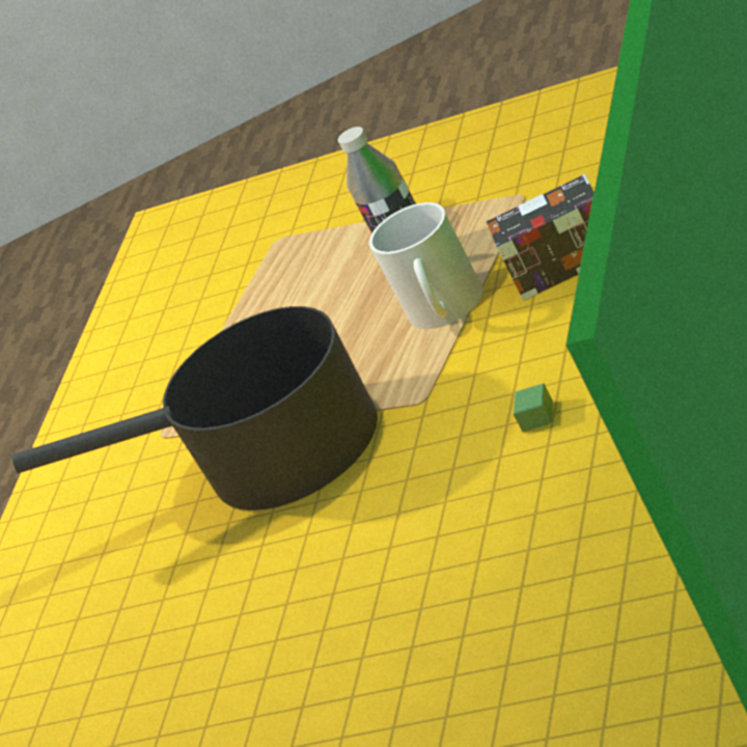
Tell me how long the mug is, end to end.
The true length of the mug, not its pixel size, is 0.5 feet.

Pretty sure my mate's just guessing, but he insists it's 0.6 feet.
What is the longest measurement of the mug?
The overall length of the mug works out to 0.5 feet.

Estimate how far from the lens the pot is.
The pot sits 8.9 feet from the camera.

